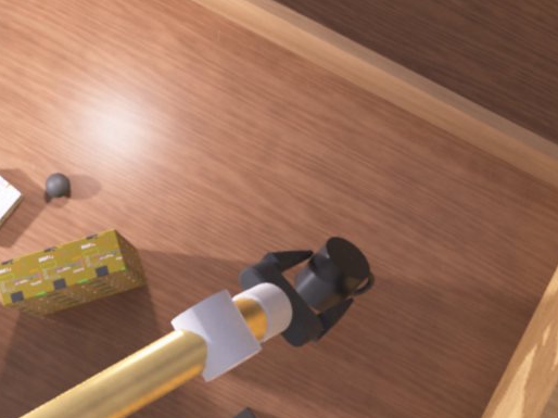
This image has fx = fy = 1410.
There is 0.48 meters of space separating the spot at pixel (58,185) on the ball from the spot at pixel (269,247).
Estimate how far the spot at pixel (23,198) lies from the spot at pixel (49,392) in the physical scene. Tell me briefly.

I get 0.43 meters.

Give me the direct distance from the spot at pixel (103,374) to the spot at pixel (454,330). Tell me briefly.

I get 0.98 meters.

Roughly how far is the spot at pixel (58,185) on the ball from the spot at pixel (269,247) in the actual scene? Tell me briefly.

No need to estimate: it's 0.48 meters.

